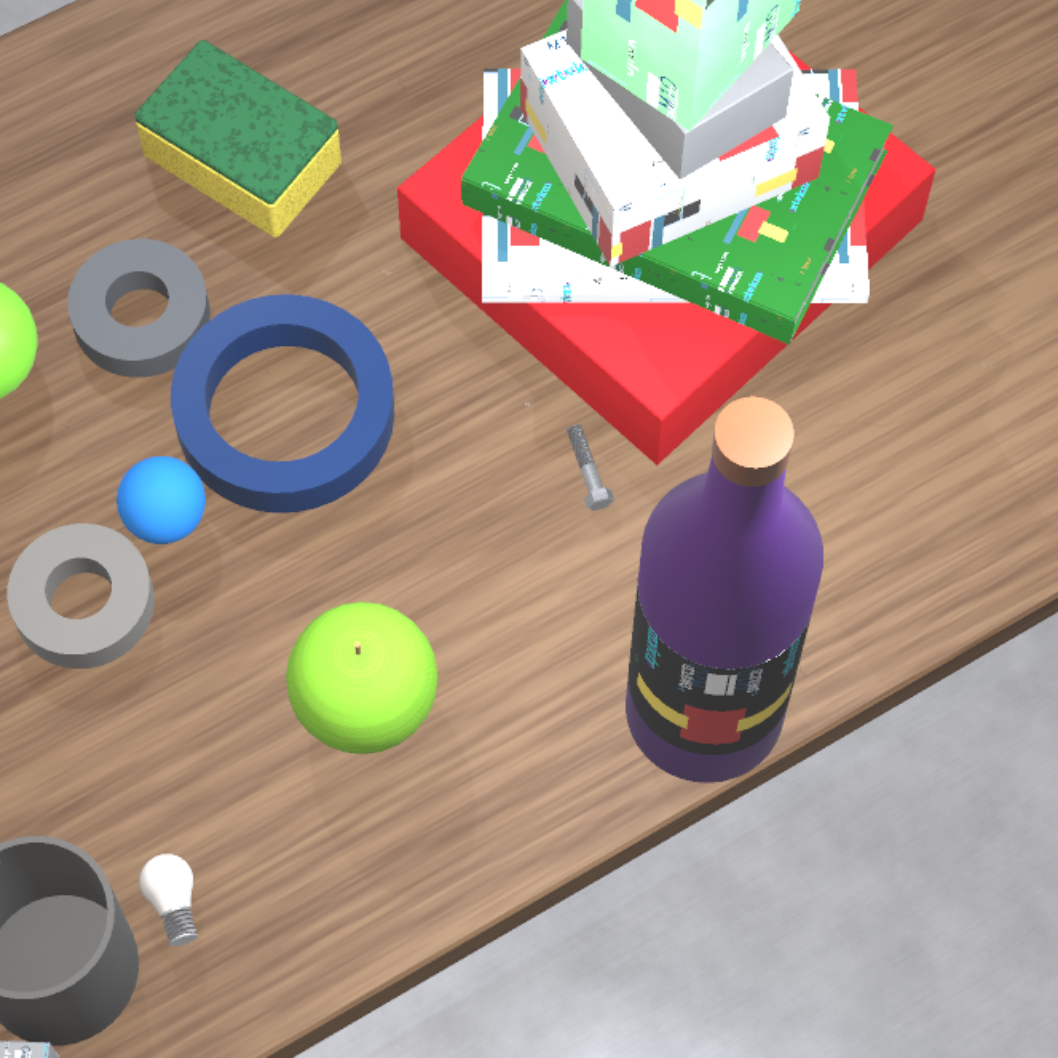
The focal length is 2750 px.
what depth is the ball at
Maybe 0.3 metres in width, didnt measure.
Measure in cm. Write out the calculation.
True size ~ 4.1 cm
Edges: (130, 530), (191, 470)
Apparent size = sqrt((191 - 130)**2 + (530 - 470)**2) = 86 px
Depth = focal length * true size / apparent size = 2750 * 4.1 / 86 = 131.1 cm
